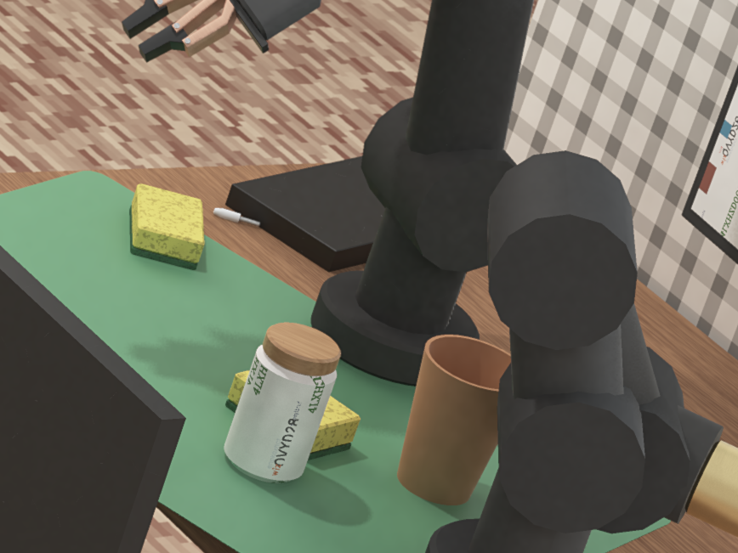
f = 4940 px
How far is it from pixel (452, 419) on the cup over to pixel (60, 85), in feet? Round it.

9

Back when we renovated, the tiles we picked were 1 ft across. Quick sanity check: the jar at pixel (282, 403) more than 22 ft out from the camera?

no

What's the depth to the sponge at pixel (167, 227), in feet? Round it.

13

